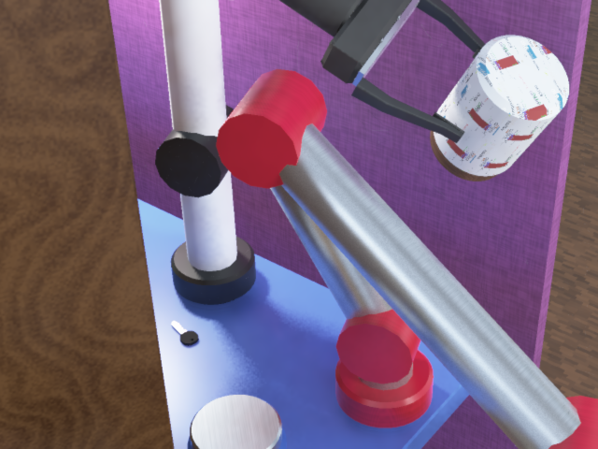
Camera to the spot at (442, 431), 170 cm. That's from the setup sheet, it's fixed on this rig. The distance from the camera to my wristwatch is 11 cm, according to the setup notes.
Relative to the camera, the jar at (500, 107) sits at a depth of 113 cm.
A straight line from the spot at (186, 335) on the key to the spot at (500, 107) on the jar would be 53 cm long.
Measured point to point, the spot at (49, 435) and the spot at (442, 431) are 88 cm apart.
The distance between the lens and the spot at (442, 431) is 170 cm.
